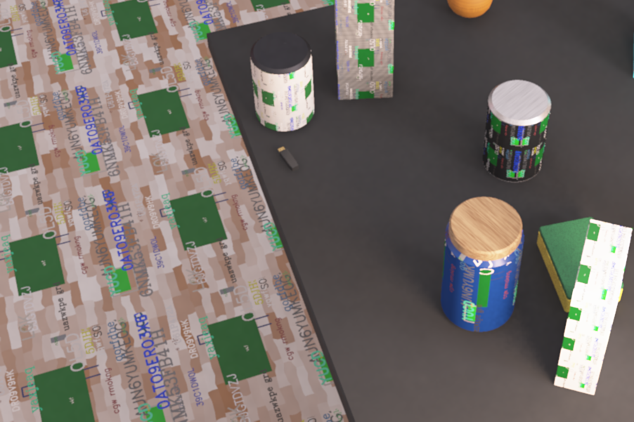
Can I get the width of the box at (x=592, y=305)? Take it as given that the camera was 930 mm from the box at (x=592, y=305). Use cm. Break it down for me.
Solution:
Depth = 93.0 cm (from the question)
Endpoints: (571, 302), (614, 312)
Apparent size = √((614 − 571)² + (312 − 302)²) = 44 px
Focal length ≈ 1210 px
True size = depth × apparent size / focal length = 93.0 × 44 / 1210 = 3.4 cm
